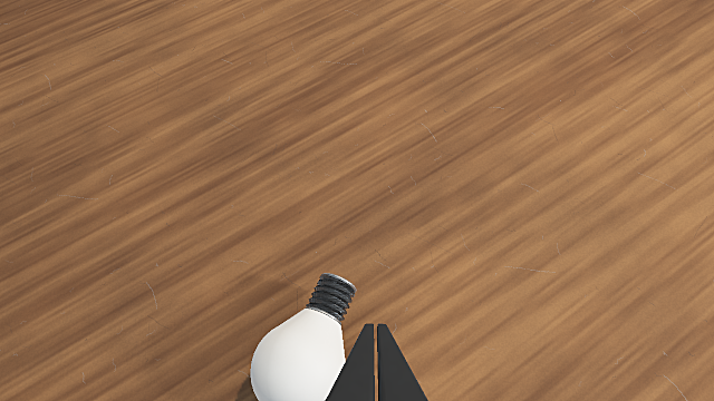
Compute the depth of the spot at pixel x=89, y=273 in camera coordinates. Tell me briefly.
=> Maybe 9.2 inches.
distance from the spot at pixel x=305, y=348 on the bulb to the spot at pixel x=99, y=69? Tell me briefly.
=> ~8.9 inches
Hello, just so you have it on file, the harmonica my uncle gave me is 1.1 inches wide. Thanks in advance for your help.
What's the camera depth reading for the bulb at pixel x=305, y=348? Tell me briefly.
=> Around 7 inches.
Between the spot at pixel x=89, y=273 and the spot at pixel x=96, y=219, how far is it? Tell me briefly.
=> Roughly 1.1 inches.
